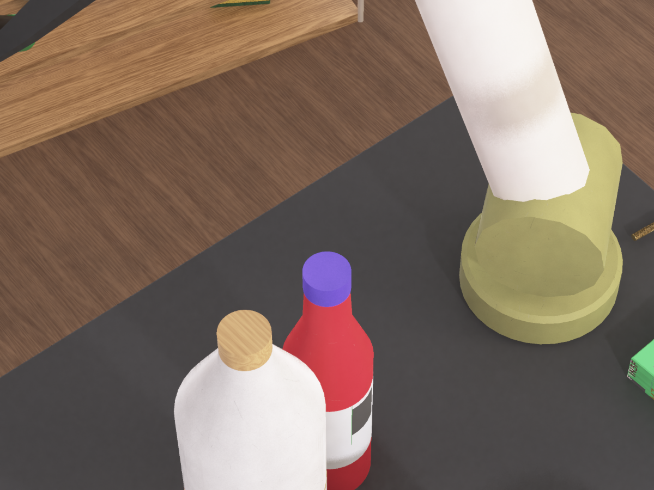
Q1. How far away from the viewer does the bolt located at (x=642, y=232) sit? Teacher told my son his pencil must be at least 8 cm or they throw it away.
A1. 141.5 cm.

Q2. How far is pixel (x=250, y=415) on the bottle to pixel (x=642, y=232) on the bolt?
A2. 50 cm.

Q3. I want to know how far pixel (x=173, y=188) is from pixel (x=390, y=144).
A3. 99.3 cm.

